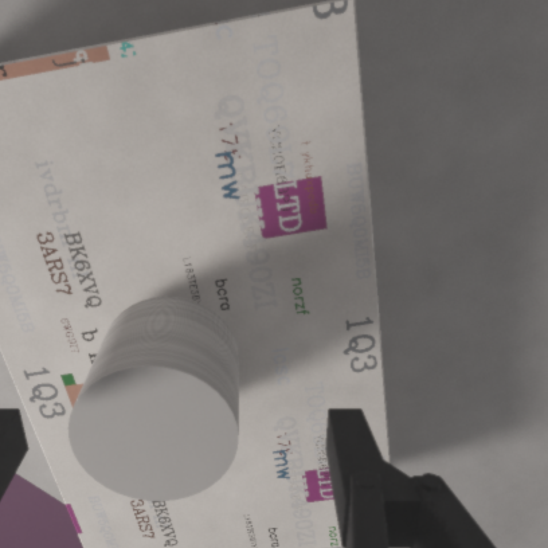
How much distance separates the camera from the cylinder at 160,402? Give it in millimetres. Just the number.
171
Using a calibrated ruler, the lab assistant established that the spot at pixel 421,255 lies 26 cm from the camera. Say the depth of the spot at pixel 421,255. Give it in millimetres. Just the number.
260
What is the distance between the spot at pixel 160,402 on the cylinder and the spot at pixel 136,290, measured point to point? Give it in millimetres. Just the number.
53
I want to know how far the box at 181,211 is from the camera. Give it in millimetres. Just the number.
195
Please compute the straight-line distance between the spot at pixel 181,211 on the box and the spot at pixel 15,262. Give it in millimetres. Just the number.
65
